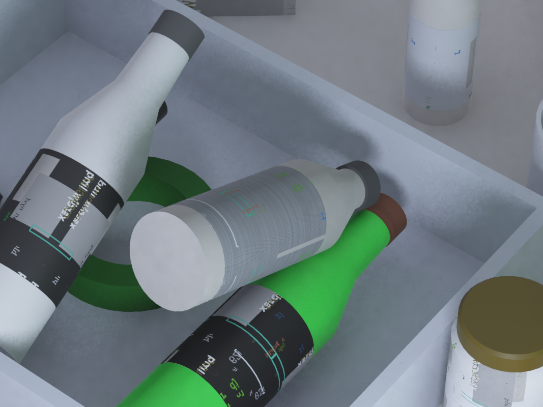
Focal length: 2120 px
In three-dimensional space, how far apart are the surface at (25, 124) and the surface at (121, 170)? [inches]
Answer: ~7.3 inches
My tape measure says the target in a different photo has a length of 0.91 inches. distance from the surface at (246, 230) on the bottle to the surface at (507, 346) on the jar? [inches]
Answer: ~6.3 inches
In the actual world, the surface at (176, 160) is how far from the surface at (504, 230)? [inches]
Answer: ~9 inches
